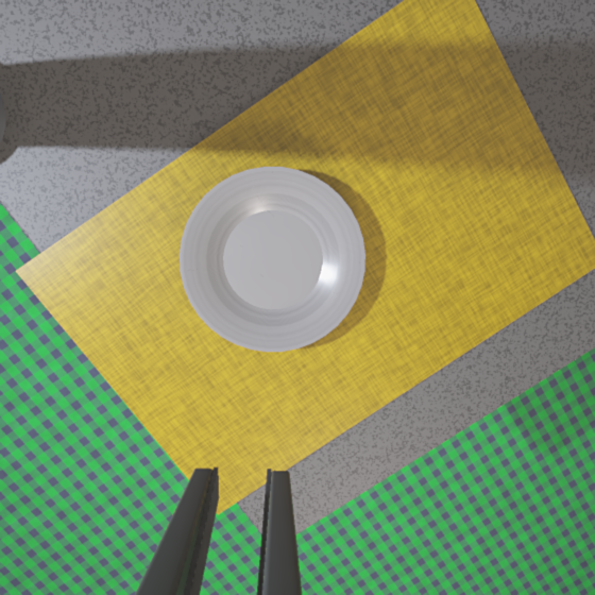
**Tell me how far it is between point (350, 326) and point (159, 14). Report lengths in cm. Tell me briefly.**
Straight line: 28.4 centimetres.

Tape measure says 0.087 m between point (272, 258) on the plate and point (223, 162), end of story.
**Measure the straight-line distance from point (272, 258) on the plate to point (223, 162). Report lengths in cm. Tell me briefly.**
It's 8.7 centimetres, as stated.

